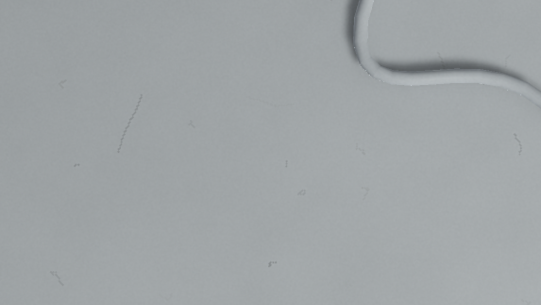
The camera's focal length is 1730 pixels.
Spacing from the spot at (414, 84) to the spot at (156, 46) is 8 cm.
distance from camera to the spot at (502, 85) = 52 cm
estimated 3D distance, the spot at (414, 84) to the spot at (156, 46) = 8 cm
